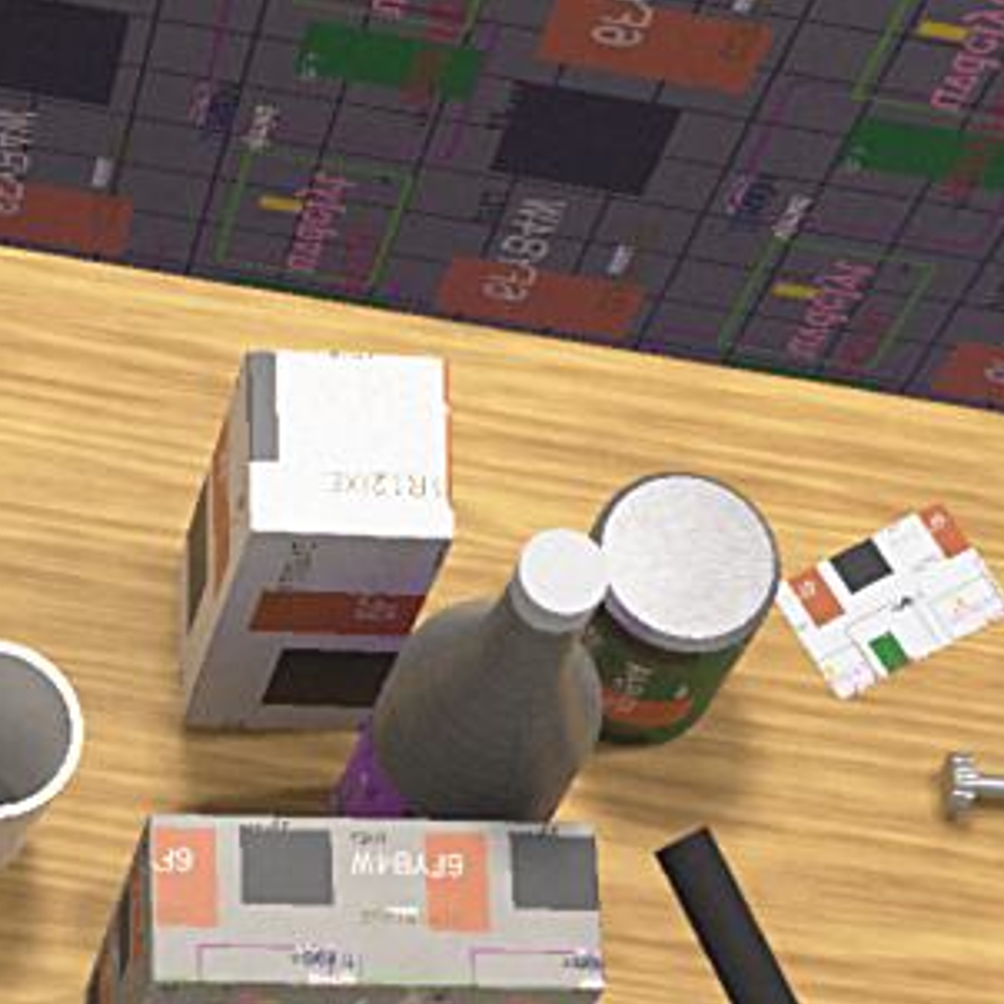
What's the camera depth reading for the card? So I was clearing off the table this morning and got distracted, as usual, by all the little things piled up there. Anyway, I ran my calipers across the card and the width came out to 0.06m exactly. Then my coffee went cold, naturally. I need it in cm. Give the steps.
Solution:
True size ≈ 6.0 cm (given)
Edge pixels: (862, 544), (921, 656)
Size in the image = √((921 - 862)² + (656 - 544)²) = 127 px
Focal length ≈ 4570 px
Distance from the camera = focal length × true size / size in the image = 4570 × 6.0 / 127 = 215.9 cm
